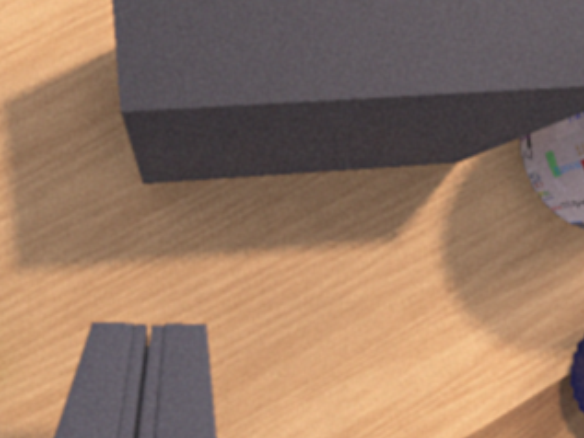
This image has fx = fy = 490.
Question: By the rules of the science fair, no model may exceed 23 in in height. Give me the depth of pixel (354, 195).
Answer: 8 in

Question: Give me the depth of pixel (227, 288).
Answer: 7.3 in

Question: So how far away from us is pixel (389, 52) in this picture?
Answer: 4.8 in

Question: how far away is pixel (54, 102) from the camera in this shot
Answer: 7 in

